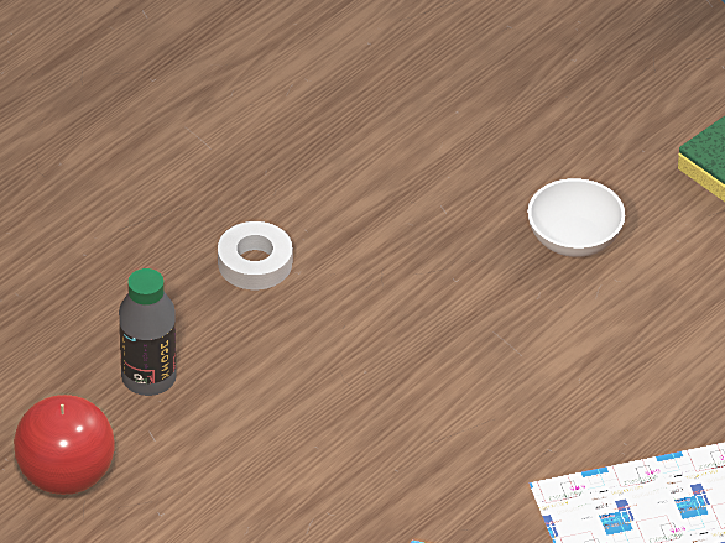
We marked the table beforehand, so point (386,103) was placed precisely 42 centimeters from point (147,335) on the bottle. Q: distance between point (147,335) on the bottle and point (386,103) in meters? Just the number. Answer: 0.42
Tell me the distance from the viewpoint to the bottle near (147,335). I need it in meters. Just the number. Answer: 3.97
